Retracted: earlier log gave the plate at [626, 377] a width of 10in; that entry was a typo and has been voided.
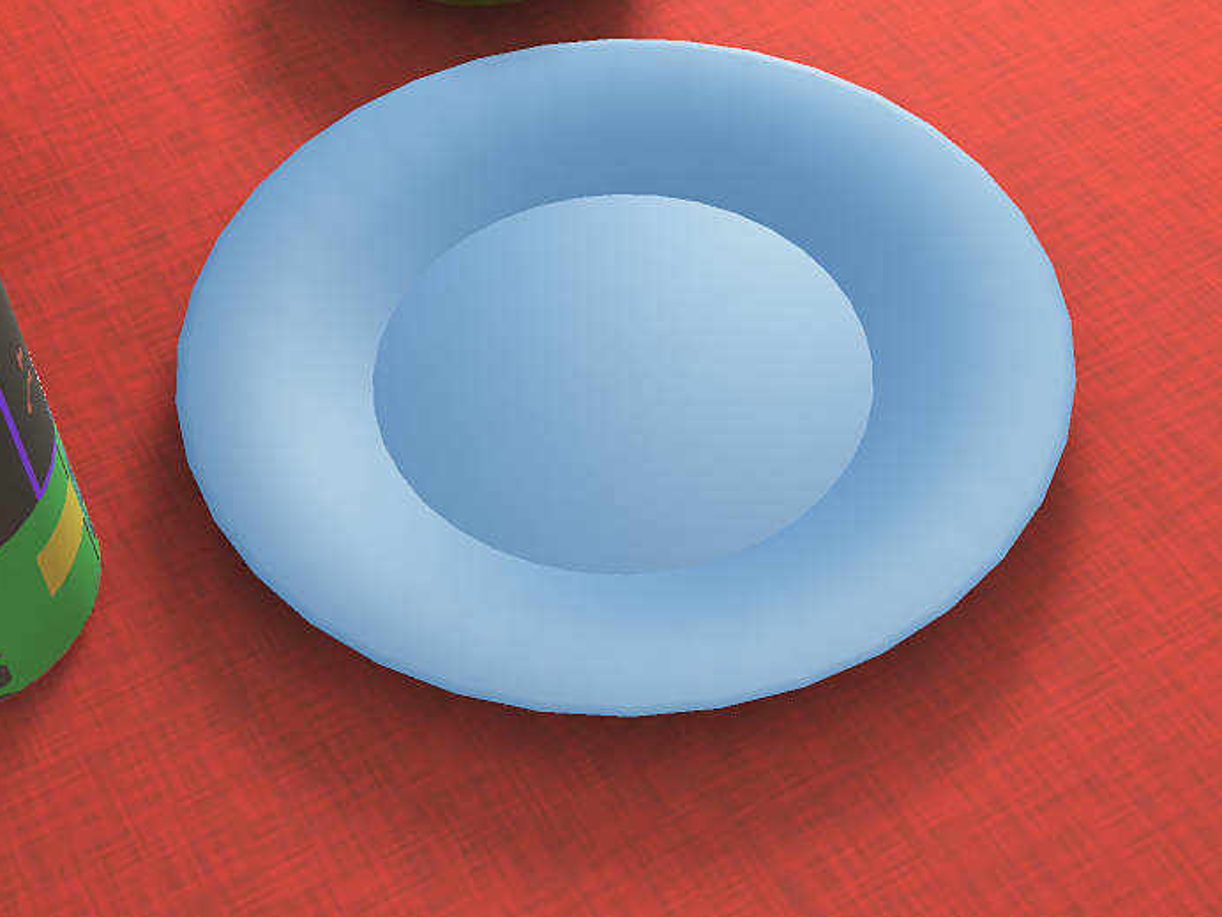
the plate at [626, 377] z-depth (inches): 19.9
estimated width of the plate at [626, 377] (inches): 8.5
